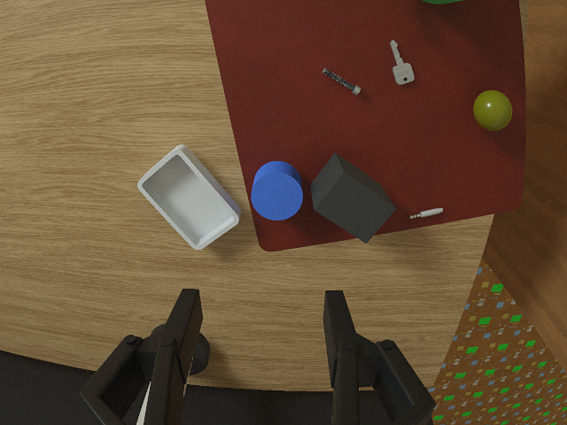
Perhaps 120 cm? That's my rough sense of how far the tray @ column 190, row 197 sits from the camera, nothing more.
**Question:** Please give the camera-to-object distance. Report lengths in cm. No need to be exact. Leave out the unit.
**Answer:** 41

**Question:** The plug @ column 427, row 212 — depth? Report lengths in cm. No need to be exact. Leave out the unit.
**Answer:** 42

